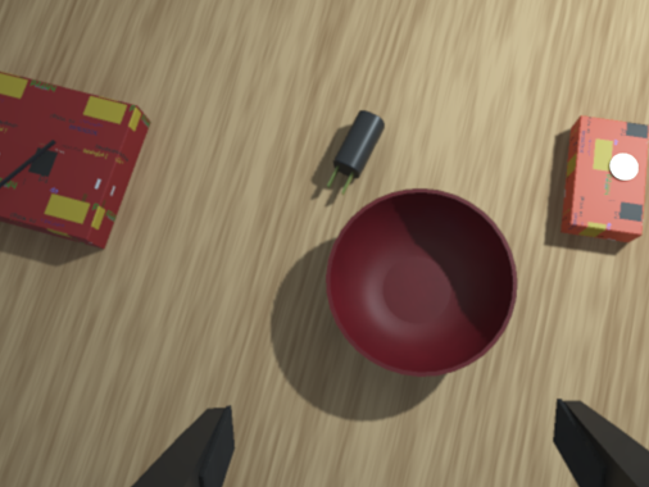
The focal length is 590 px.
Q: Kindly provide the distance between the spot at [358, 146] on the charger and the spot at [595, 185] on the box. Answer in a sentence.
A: Measured point to point, the spot at [358, 146] on the charger and the spot at [595, 185] on the box are 184 mm apart.
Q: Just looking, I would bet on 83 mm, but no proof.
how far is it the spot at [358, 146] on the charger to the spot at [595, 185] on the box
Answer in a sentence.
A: Taking depth into account, the spot at [358, 146] on the charger and the spot at [595, 185] on the box are 184 mm apart.
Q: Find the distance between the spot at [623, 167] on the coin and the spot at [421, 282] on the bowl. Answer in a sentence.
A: Between the spot at [623, 167] on the coin and the spot at [421, 282] on the bowl, the distance is 178 mm.
